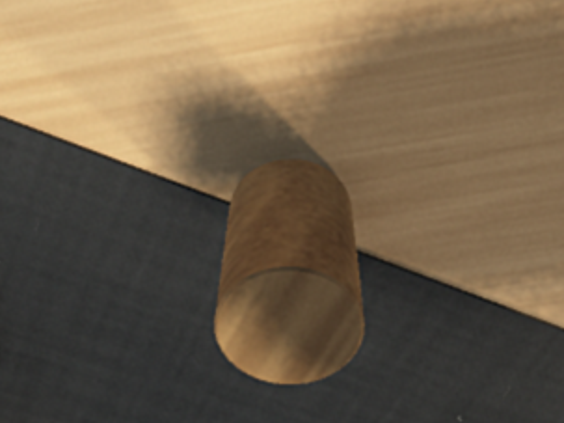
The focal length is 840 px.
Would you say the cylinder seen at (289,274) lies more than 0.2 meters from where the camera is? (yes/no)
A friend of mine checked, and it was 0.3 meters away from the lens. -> yes
